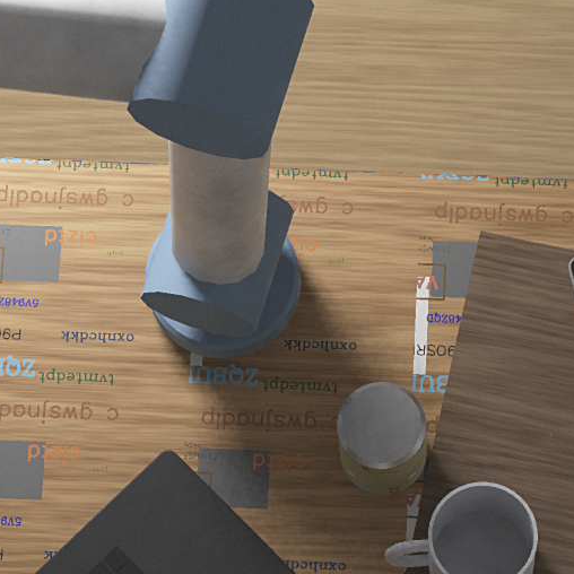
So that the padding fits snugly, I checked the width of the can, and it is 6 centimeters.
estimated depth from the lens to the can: 226 centimeters
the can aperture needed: 6 centimeters
